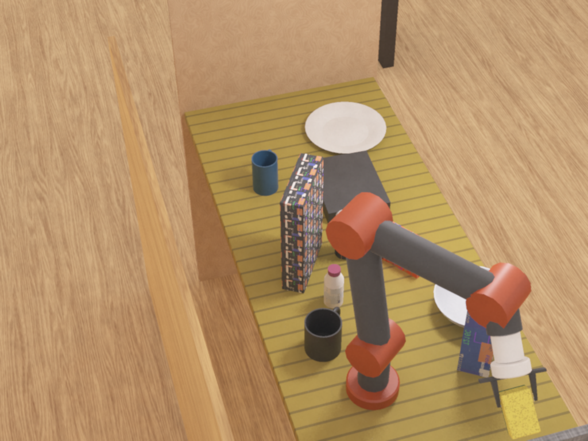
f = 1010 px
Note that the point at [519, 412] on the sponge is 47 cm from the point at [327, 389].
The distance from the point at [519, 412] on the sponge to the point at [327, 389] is 47 cm.
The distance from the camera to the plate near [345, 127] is 287 cm.
